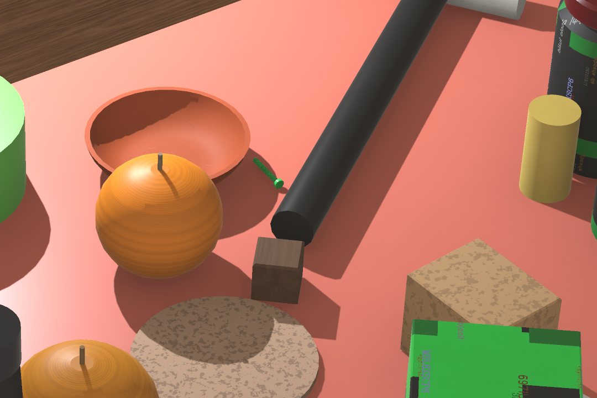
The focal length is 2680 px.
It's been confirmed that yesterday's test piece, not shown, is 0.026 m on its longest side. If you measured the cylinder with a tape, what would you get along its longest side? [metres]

0.06

